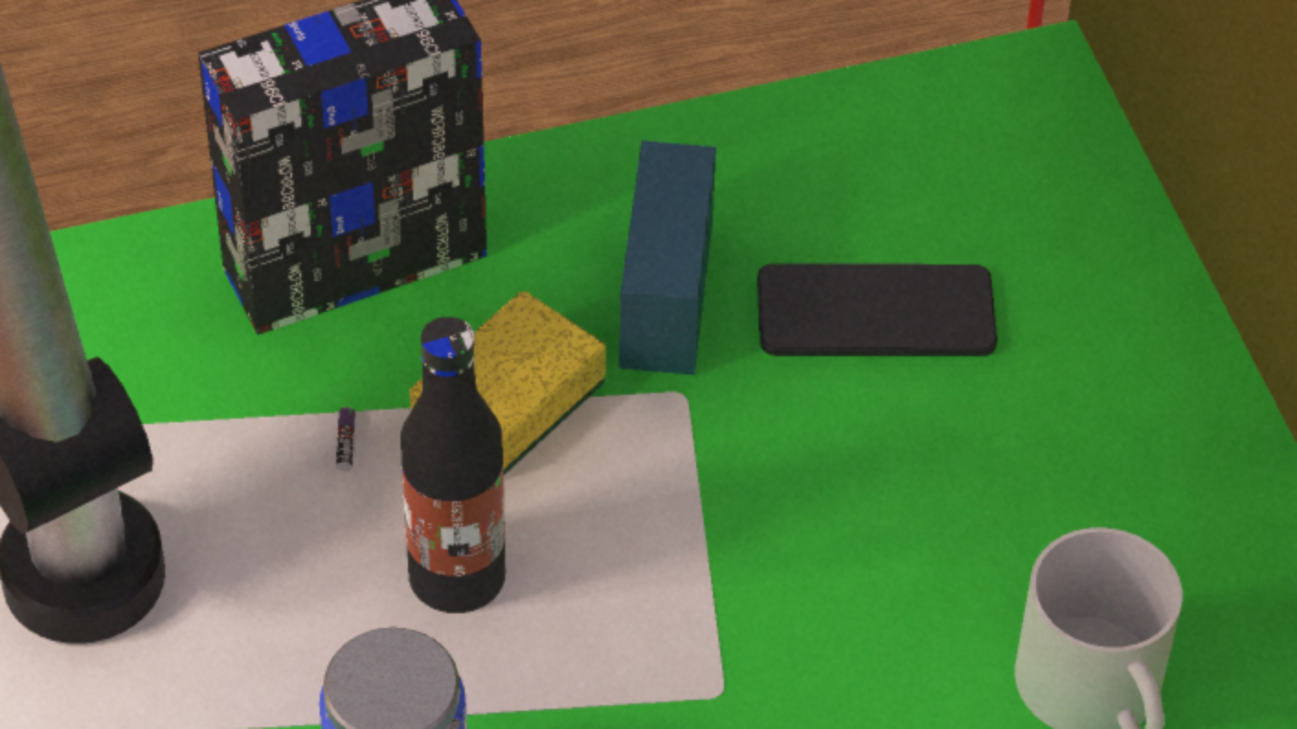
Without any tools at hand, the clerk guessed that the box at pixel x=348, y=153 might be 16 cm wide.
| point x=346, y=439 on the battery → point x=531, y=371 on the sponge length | 12 cm. |
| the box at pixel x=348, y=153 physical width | 18 cm. |
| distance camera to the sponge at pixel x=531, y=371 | 220 cm. |
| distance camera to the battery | 220 cm. |
